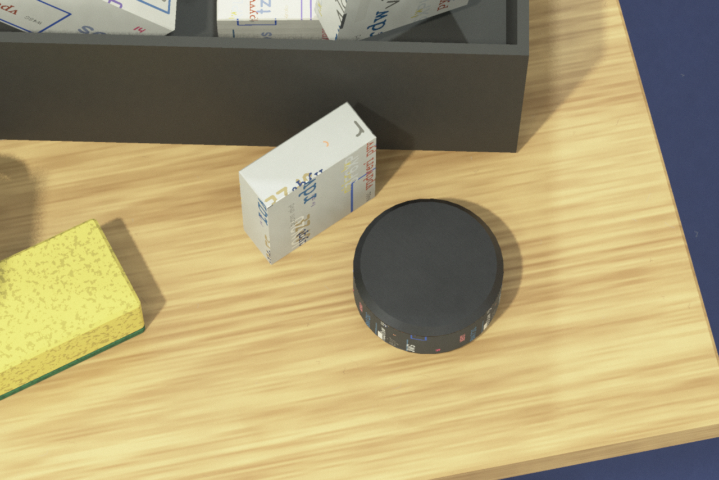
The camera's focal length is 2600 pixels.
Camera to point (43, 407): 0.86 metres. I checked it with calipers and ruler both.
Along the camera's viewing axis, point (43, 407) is 0.86 metres out.
